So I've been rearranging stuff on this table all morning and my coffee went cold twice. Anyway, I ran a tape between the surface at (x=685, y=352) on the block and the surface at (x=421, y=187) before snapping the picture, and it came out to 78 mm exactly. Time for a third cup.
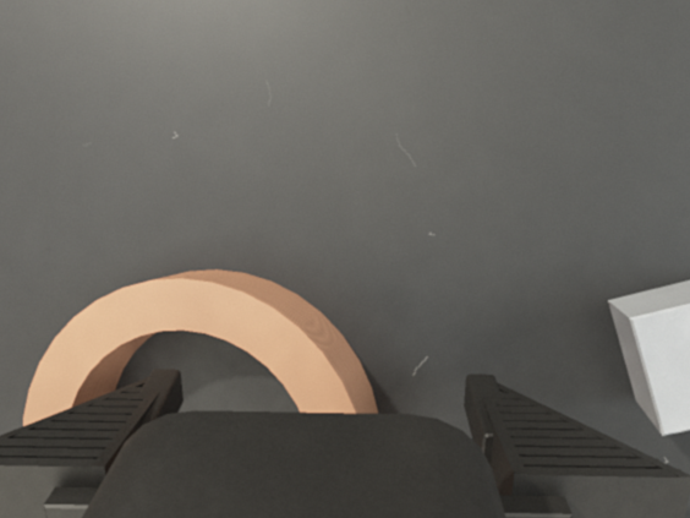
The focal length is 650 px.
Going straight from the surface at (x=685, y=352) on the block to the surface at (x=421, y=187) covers 78 mm.
